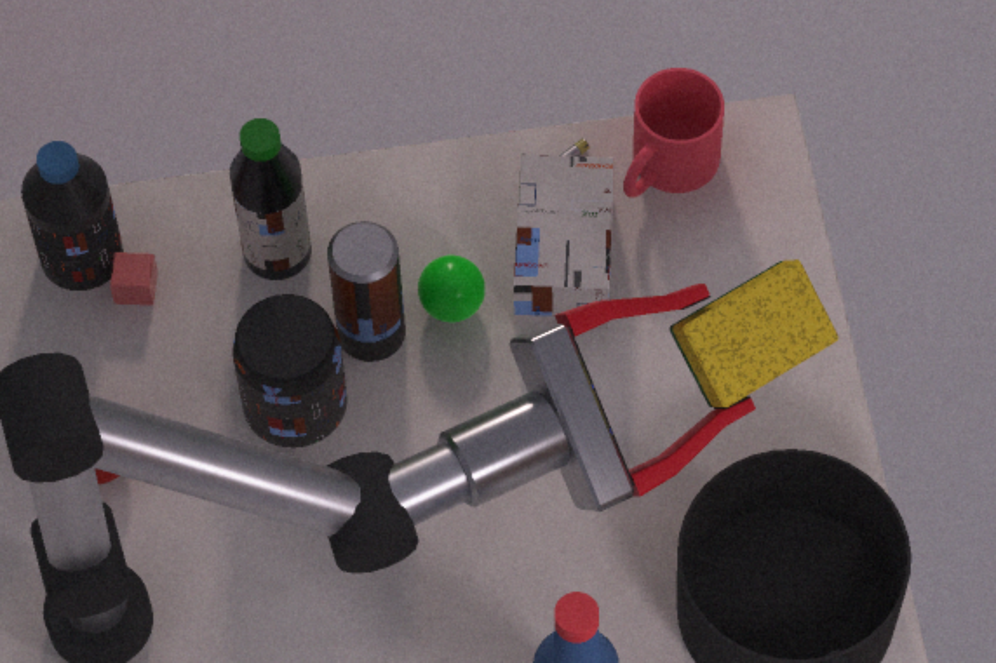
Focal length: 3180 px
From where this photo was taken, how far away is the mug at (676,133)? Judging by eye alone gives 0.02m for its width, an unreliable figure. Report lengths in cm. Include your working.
Actual span ≈ 7.1 cm
Endpoints: (634, 129), (722, 141)
Span in pixels = √((722 − 634)² + (141 − 129)²) = 89 px
Distance = focal length × actual span / span in pixels = 3180 × 7.1 / 89 = 253.7 cm
